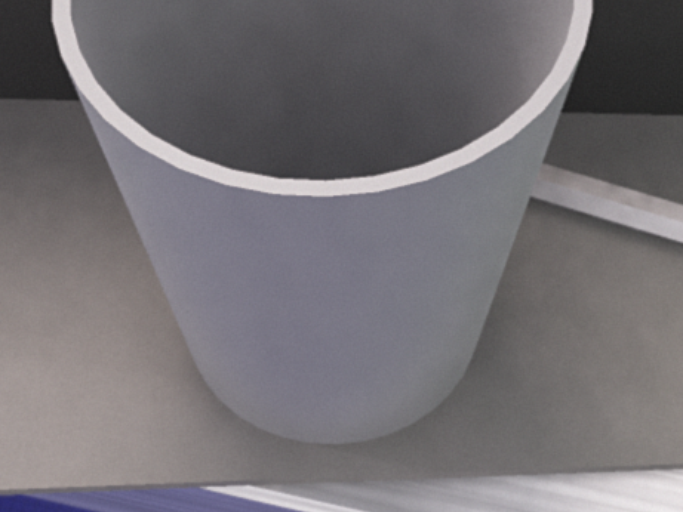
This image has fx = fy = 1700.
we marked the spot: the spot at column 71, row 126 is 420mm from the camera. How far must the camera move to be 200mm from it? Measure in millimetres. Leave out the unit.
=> 220
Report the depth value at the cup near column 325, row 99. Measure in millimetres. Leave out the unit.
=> 377
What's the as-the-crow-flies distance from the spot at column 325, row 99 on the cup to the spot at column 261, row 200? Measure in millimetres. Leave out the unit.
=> 106
